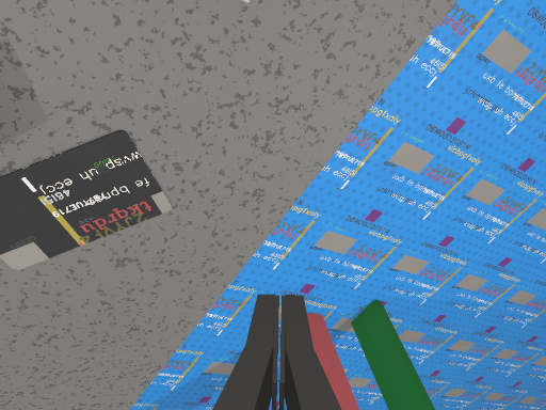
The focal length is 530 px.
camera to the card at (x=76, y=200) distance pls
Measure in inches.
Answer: roughly 9.7 inches
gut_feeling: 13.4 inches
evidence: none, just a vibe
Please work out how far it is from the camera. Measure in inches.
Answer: roughly 9.7 inches
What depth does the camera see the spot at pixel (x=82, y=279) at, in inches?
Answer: roughly 11.2 inches
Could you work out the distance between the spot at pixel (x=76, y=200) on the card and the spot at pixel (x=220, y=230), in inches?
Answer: roughly 3 inches
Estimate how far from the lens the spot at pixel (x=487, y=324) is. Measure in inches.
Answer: roughly 85.7 inches
